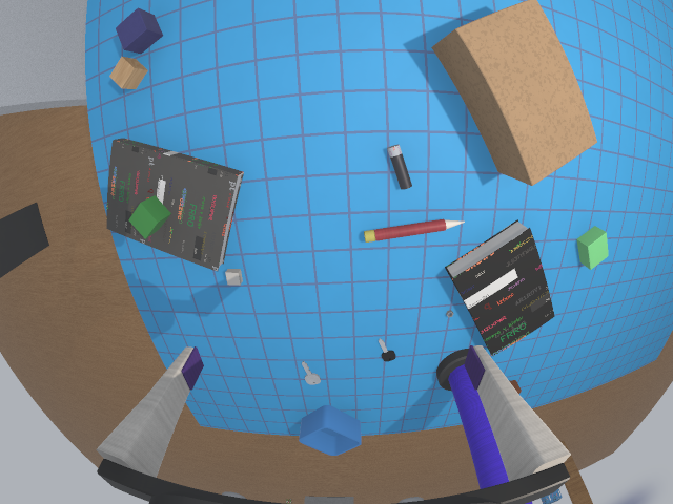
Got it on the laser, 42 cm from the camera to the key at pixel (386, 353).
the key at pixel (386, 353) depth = 42 cm
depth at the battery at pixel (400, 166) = 29.9 cm
